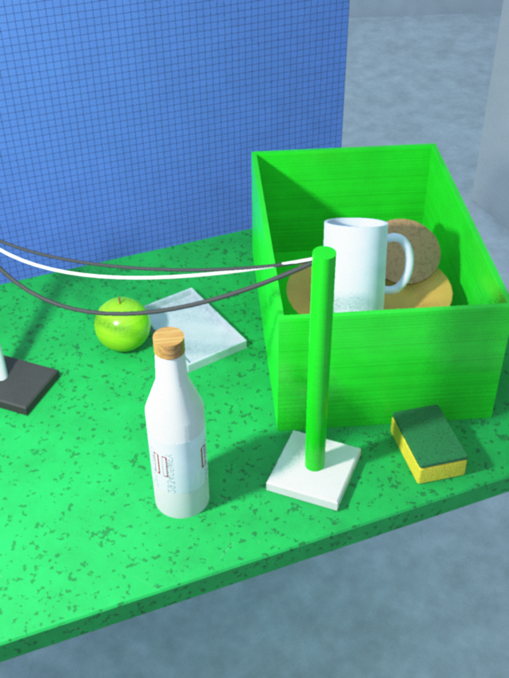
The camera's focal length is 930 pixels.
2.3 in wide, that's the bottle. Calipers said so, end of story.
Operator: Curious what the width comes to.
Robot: 2.3 in.
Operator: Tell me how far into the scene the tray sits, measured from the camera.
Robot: 50.1 in.
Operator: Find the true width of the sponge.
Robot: 2.5 in.
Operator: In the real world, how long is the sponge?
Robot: 3.6 in.
